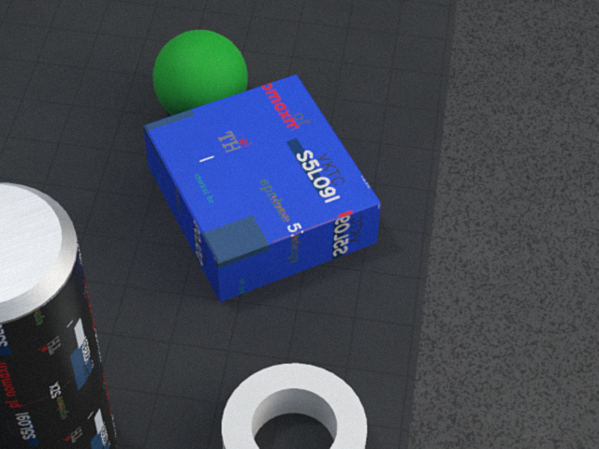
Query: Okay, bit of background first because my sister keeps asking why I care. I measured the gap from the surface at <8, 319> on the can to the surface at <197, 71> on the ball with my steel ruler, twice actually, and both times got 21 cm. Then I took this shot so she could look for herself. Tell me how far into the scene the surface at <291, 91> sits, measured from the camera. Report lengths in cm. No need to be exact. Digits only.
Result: 55
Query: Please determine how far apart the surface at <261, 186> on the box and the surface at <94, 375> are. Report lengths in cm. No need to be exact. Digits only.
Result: 13
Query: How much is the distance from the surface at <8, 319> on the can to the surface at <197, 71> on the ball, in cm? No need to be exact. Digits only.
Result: 21
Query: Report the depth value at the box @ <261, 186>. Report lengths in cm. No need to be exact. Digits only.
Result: 52
